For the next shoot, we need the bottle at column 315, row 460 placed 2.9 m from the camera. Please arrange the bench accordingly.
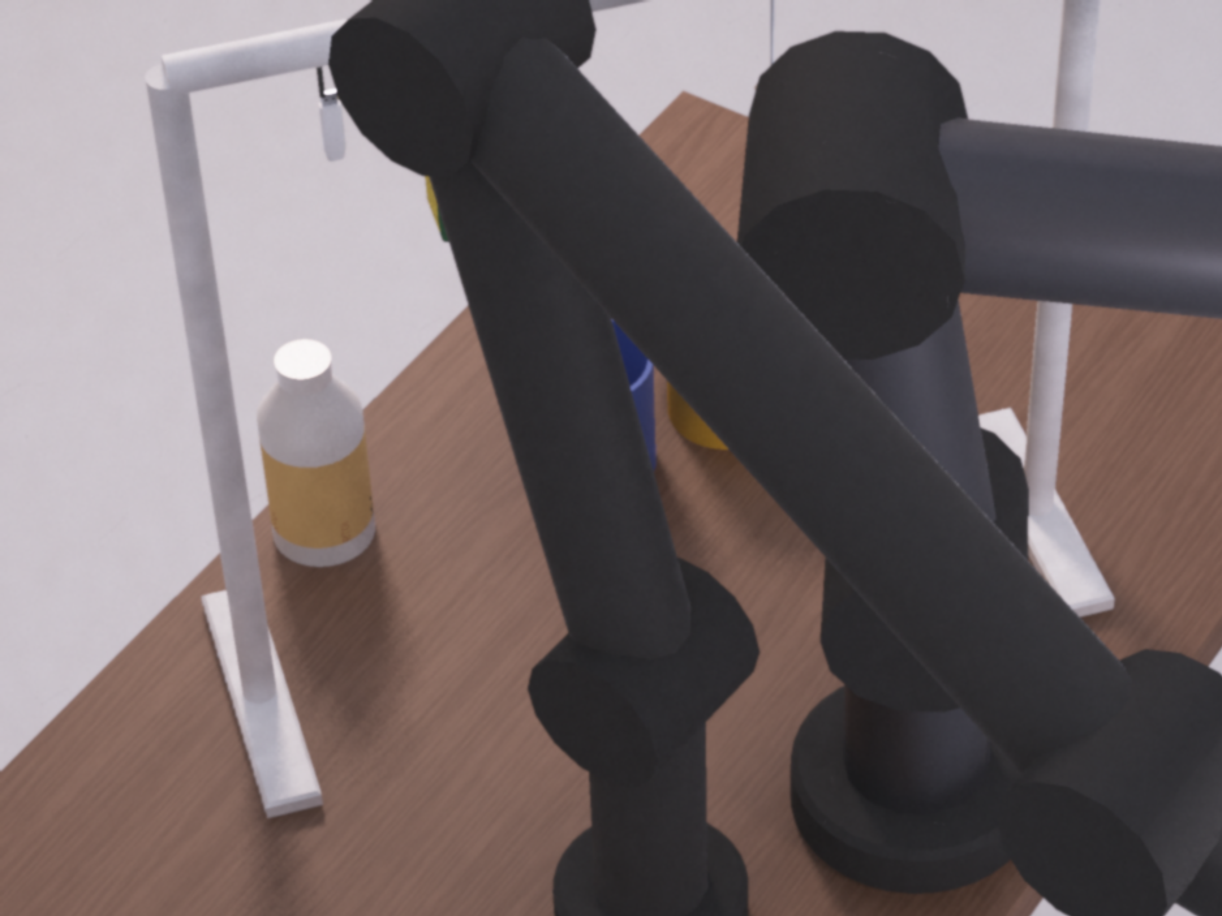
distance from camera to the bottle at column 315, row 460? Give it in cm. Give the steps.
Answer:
Actual span: about 5.7 cm
Endpoints: (263, 459), (366, 446)
Span in the image = sqrt((366 - 263)^2 + (459 - 446)^2) = 104 px
Focal length: about 3510 px
Distance from the camera = focal length * actual span / span in the image = 3510 * 5.7 / 104 = 192.4 cm
